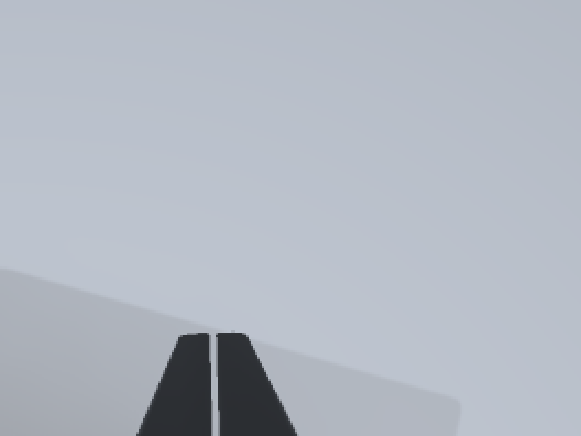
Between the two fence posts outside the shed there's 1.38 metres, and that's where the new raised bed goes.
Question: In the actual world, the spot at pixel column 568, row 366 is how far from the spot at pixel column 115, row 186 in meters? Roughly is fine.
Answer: 0.09

